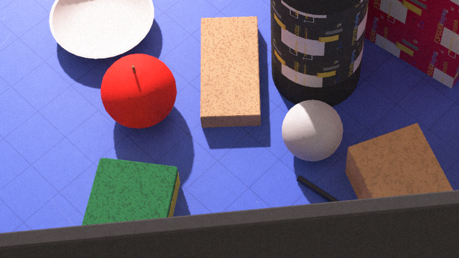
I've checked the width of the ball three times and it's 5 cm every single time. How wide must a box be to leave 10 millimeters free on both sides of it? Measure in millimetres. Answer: 70 millimeters
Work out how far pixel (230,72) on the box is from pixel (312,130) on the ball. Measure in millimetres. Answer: 107 millimeters
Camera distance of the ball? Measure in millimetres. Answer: 816 millimeters
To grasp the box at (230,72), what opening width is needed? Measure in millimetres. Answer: 51 millimeters
